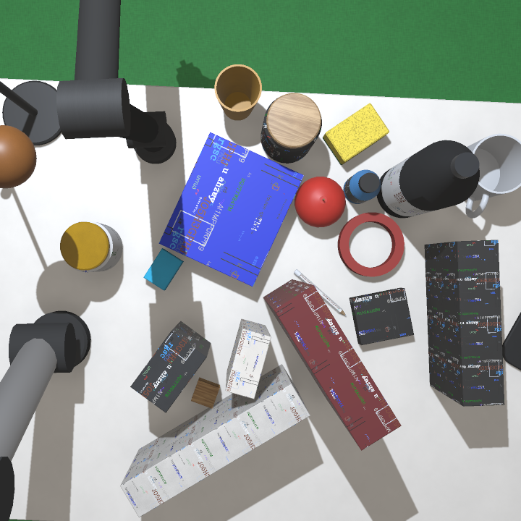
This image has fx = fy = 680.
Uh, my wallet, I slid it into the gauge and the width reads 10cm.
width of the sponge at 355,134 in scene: 5.6cm
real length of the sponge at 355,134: 9.4cm
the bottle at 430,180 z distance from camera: 87.1cm
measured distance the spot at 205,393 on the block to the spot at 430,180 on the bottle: 49.2cm
